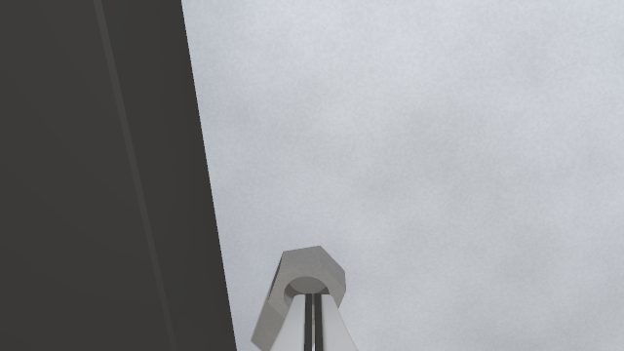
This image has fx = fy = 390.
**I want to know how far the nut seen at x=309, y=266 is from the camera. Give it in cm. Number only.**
10.5

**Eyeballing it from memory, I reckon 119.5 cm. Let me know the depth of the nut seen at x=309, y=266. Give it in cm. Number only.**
10.5

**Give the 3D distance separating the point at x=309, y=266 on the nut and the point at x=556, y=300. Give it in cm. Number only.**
7.6

